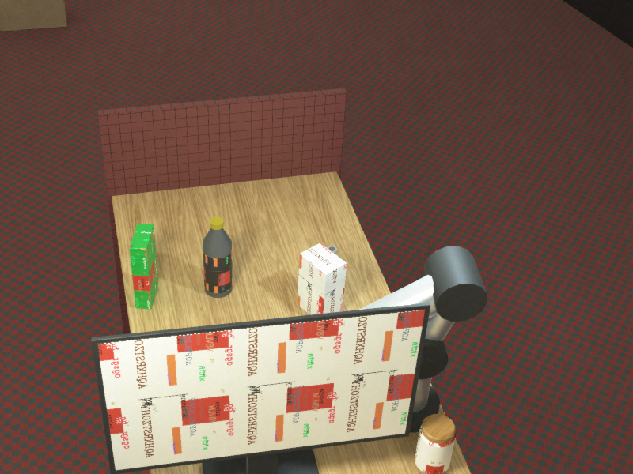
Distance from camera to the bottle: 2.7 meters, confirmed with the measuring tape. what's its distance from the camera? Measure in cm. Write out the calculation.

Distance = 270.0 cm (given)
No estimate is needed, so the answer is 270.0 cm.
